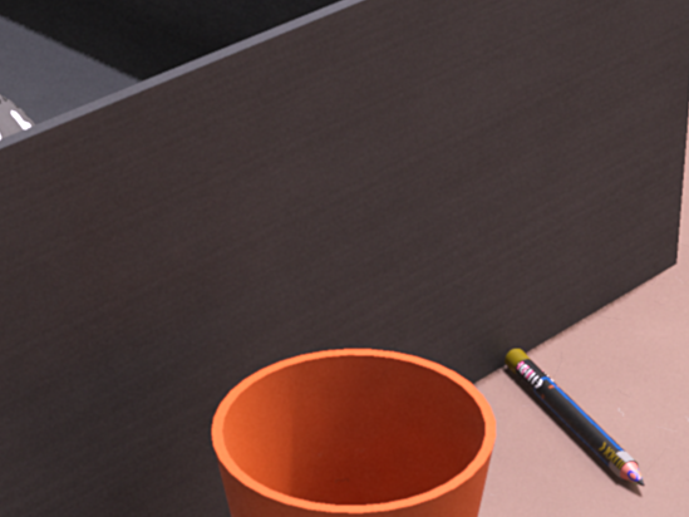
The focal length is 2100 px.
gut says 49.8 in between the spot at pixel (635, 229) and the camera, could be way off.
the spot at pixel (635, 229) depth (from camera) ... 32.1 in
